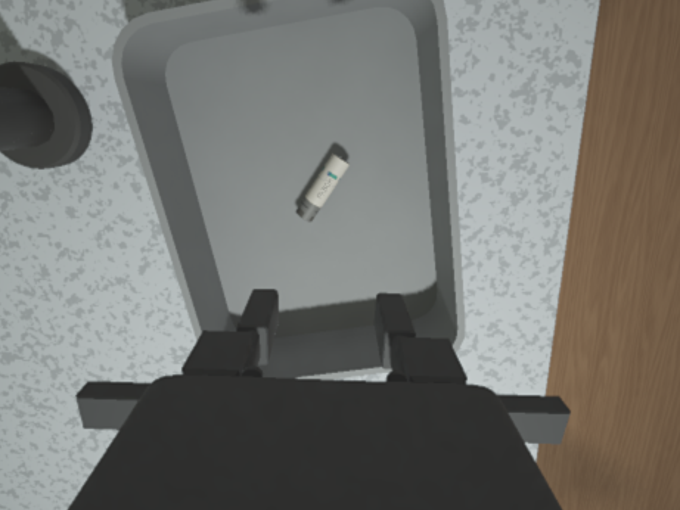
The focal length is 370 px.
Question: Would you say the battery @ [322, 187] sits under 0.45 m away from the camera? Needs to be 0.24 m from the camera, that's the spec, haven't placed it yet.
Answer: yes

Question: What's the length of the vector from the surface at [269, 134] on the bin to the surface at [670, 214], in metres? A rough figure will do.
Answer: 1.23

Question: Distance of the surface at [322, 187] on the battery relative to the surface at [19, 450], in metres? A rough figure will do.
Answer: 0.51

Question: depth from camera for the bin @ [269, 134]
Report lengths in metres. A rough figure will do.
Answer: 0.33

